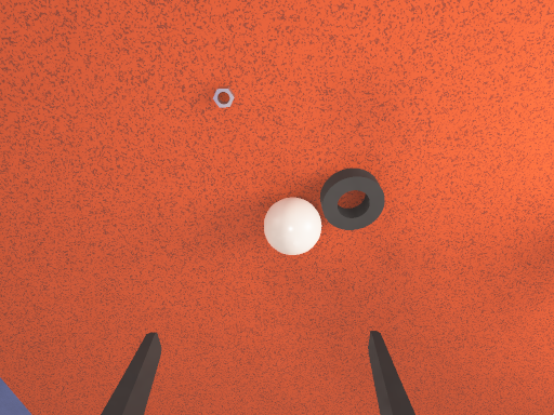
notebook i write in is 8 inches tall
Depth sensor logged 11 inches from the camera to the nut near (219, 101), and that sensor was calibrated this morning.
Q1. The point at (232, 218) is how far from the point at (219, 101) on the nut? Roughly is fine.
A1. approx. 4 inches

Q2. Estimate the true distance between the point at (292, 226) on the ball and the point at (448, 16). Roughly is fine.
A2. approx. 7 inches

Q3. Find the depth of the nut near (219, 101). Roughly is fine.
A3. 11 inches

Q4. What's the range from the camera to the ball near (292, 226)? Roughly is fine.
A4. approx. 11 inches

